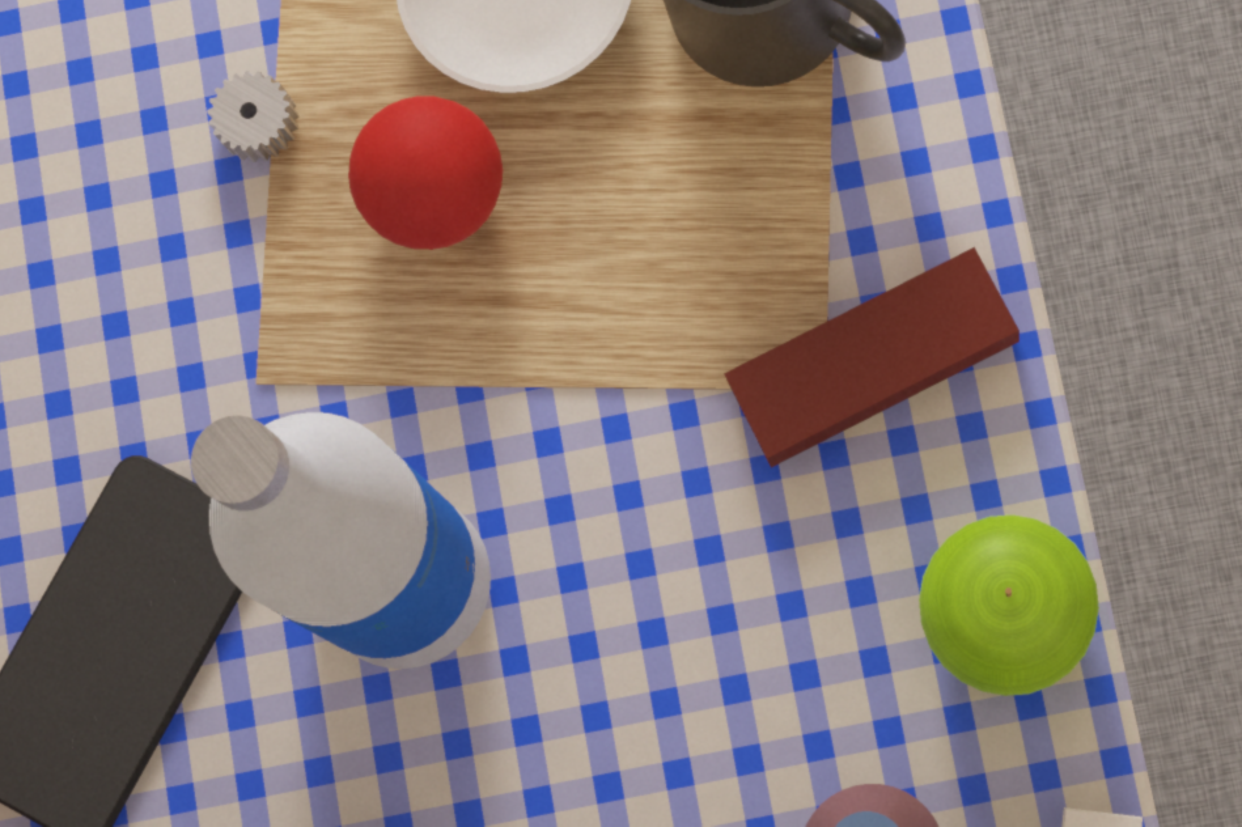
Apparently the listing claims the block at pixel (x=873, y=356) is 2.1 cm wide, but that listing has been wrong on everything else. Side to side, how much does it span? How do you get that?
Distance ≈ 132.3 cm
Edge pixels: (850, 310), (897, 403)
Size in pixels = √((897 − 850)² + (403 − 310)²) = 104 px
Focal length ≈ 3120 px
True size = distance × size in pixels / focal length = 132.3 × 104 / 3120 = 4.4 cm
